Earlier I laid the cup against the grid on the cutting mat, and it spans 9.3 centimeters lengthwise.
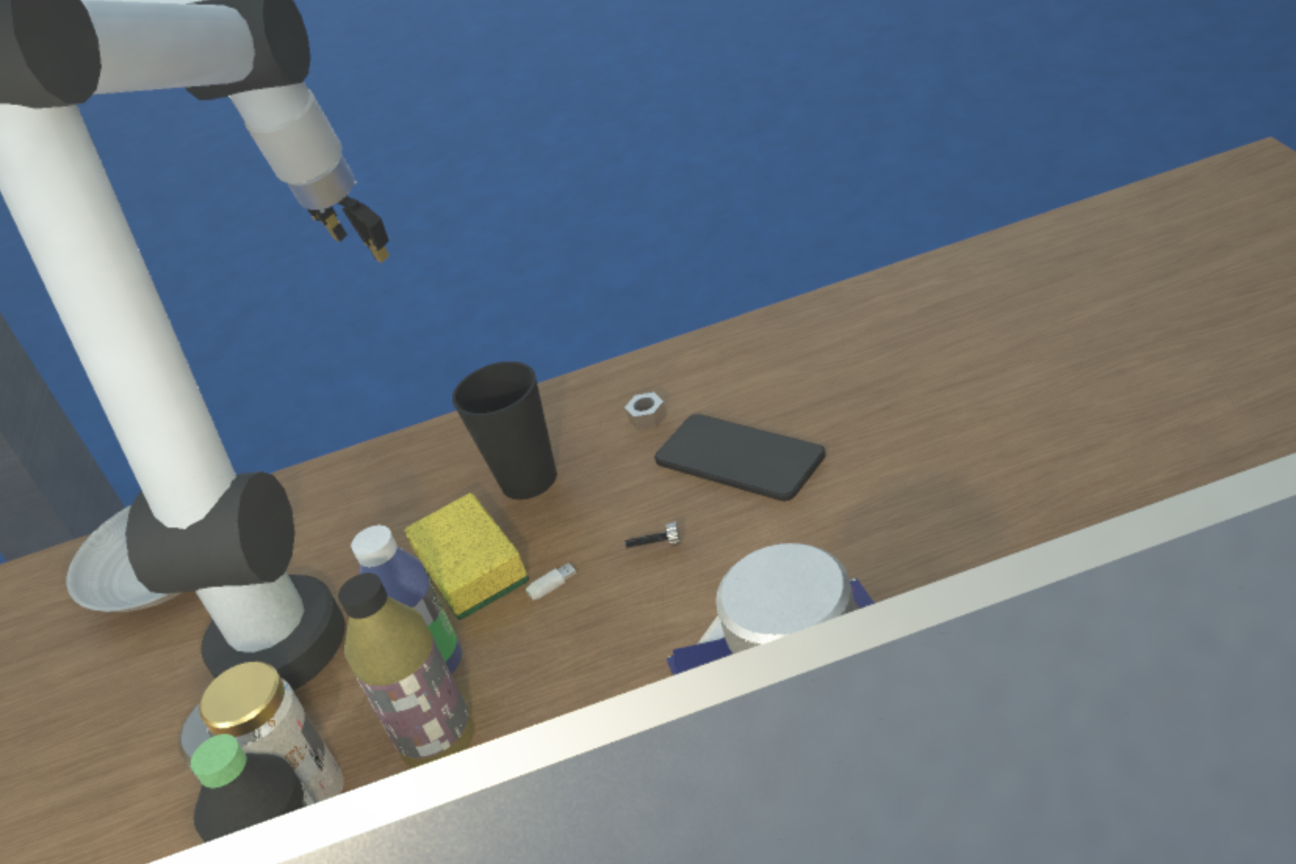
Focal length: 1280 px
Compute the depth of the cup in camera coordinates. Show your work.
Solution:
Actual span: about 9.3 cm (your figure)
Endpoints: (483, 366), (544, 490)
Span in pixels = sqrt((544 - 483)^2 + (490 - 366)^2) = 138 px
Distance from the camera = focal length * actual span / span in pixels = 1280 * 9.3 / 138 = 86.3 cm
